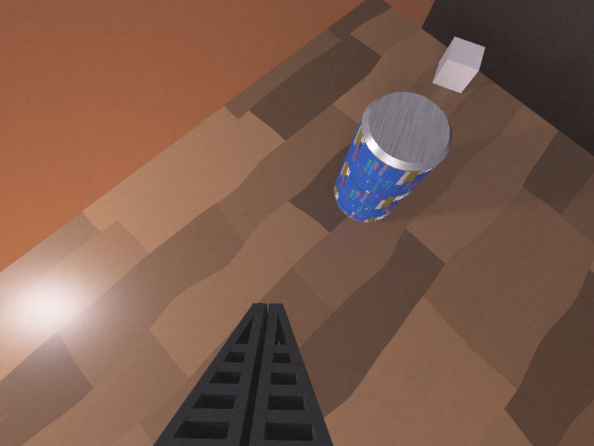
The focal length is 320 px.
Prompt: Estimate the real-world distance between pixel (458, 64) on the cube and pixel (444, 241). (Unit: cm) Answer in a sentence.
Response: The segment joining pixel (458, 64) on the cube and pixel (444, 241) has a length of 20.1 centimeters.

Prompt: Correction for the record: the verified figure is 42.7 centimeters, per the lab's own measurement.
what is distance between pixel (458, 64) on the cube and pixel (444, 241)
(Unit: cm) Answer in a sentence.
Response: The straight-line distance between pixel (458, 64) on the cube and pixel (444, 241) is 42.7 centimeters.

